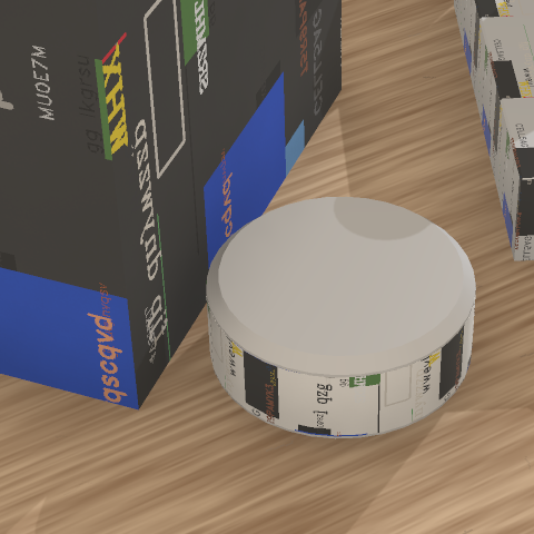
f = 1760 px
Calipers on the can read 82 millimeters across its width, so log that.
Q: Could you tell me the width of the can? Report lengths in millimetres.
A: 82 millimeters
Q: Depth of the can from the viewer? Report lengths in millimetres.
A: 536 millimeters
